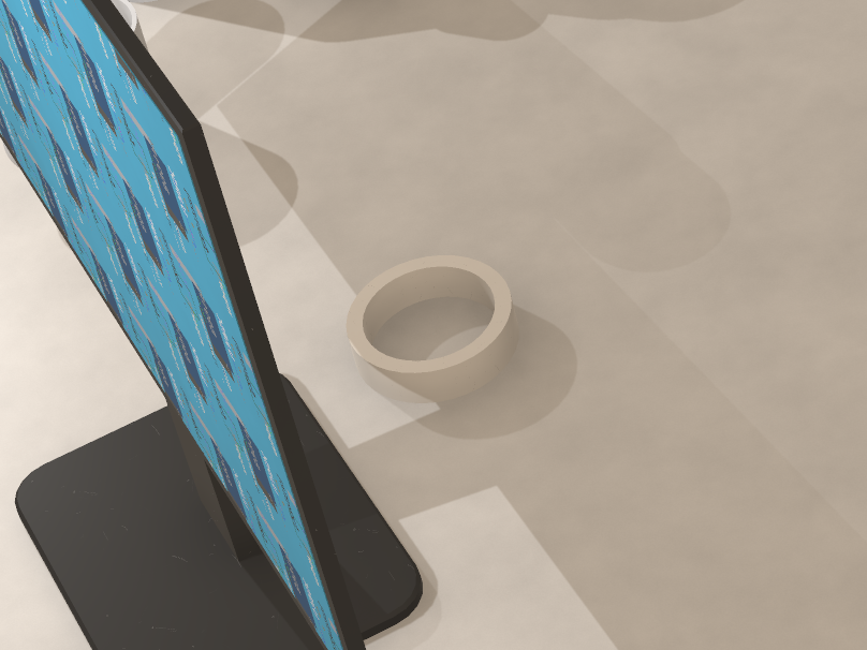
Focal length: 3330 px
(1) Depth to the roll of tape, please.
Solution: Roughly 1.84 metres
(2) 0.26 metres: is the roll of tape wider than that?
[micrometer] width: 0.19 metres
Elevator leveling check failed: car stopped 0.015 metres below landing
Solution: Nope
